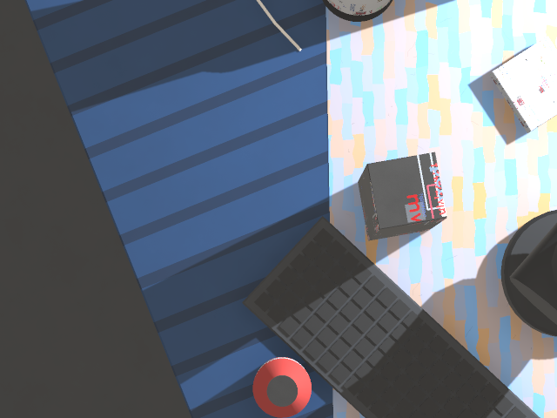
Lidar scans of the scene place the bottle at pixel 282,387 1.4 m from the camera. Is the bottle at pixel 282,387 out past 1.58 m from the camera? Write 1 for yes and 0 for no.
0

